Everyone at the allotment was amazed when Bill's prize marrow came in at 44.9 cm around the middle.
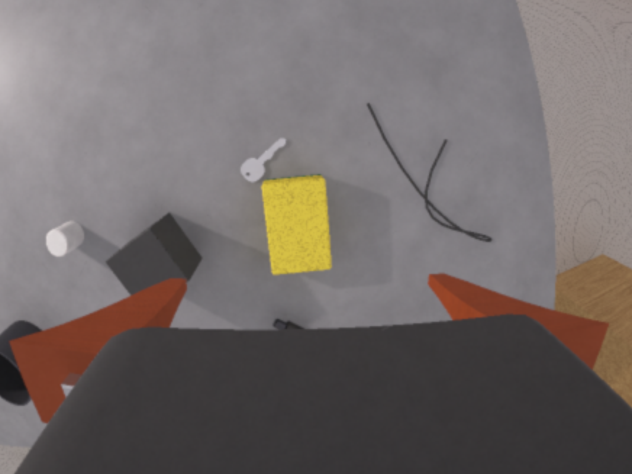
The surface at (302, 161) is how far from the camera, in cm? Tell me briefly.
Around 36.6 cm.
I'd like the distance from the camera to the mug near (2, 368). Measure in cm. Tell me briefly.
Maybe 37.3 cm.
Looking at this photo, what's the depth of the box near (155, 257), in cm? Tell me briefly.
Approximately 32 cm.
